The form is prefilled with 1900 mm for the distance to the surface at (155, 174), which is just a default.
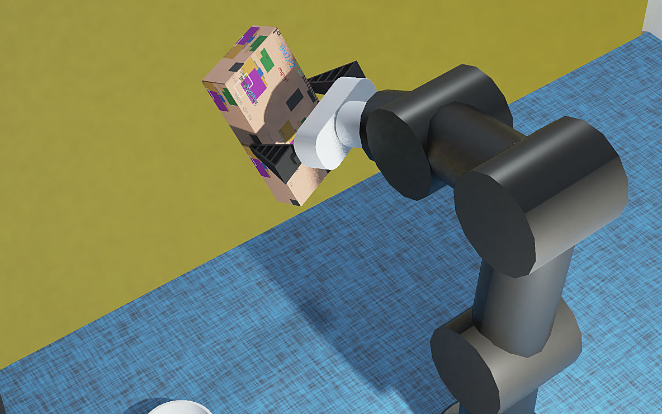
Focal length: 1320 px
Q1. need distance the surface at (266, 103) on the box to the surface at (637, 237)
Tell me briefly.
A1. Around 515 mm, point to point.

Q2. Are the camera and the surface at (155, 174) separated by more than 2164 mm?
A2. Yes

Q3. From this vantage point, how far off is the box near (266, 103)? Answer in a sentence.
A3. It's roughly 1368 mm from the lens.

